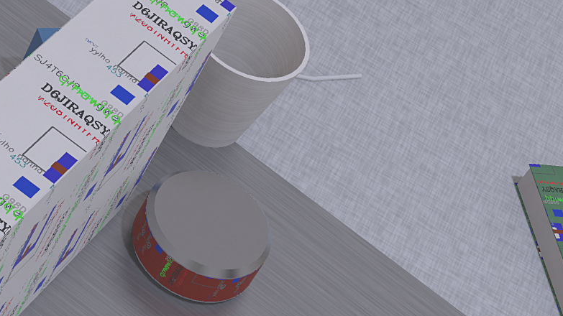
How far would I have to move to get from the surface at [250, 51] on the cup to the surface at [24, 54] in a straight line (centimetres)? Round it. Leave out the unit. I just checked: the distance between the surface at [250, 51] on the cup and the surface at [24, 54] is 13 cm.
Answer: 13
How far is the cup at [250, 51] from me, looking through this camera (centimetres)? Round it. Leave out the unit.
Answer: 113
